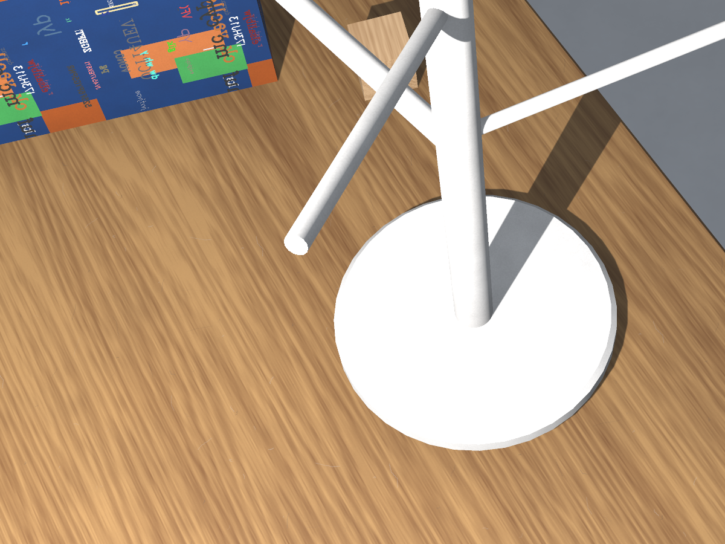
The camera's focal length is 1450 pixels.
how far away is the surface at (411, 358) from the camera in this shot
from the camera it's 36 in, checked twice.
36 in
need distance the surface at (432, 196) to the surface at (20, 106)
About 12 in
